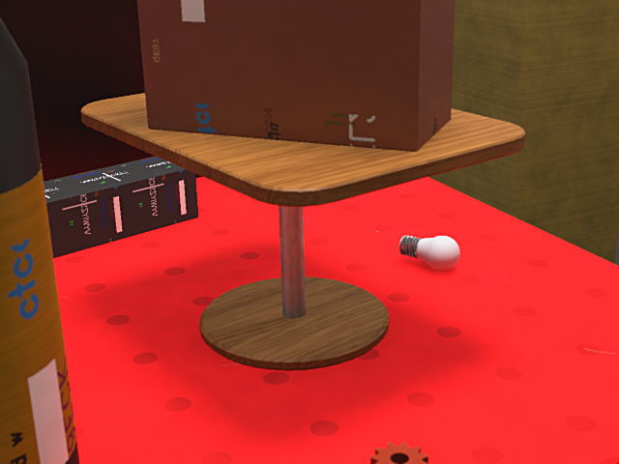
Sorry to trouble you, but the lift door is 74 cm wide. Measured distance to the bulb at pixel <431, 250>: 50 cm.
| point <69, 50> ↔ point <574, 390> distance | 39 cm. |
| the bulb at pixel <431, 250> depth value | 50 cm. |
